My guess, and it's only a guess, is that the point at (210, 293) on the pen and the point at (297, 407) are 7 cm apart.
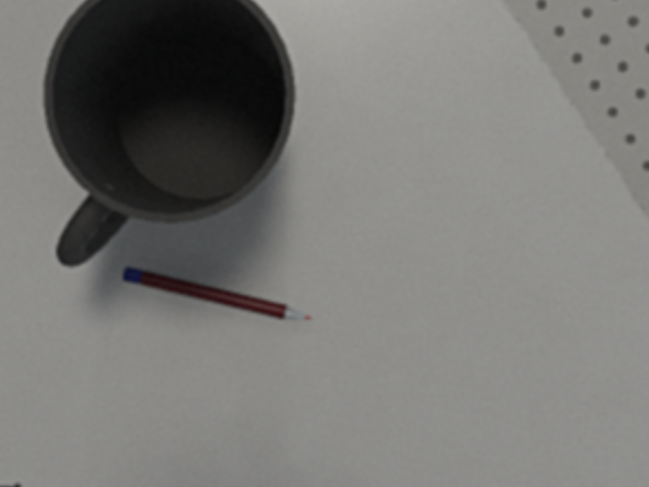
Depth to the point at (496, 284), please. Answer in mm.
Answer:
376 mm
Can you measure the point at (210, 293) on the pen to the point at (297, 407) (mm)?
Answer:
69 mm
